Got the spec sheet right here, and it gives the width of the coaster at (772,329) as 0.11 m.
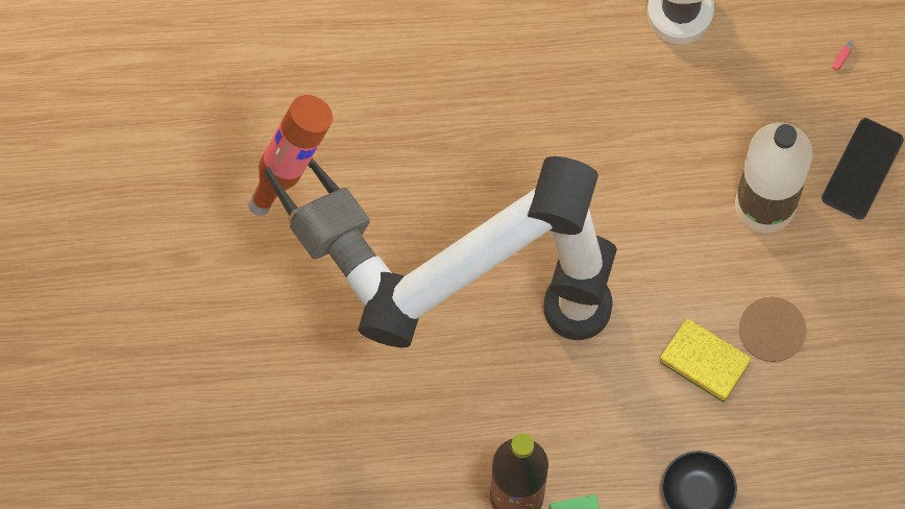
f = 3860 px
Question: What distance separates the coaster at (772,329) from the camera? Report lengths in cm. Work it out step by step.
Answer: Actual span = 11.0 cm (given)
Edge pixels: (739, 329), (805, 329)
Span in the image = 805 - 739 = 66 px
Depth = focal length × actual span / span in the image = 3860 × 11.0 / 66 = 643.3 cm
